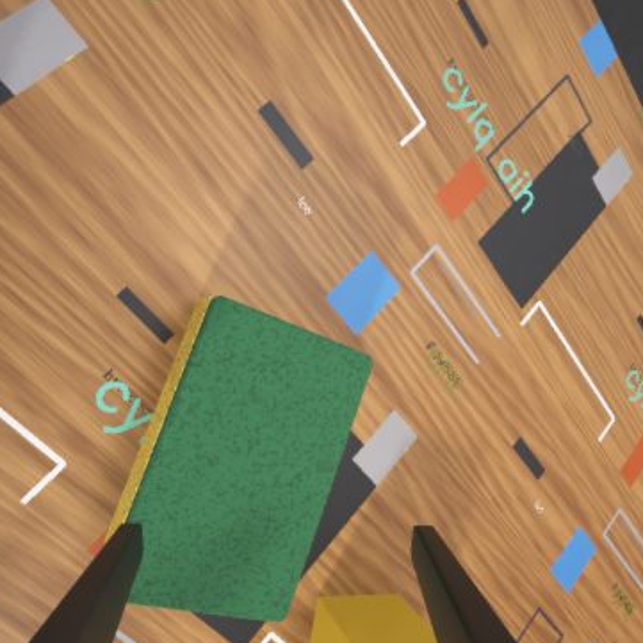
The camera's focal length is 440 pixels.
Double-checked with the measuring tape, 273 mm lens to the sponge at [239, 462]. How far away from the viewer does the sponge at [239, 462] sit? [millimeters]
273 mm, going by the figure you gave.
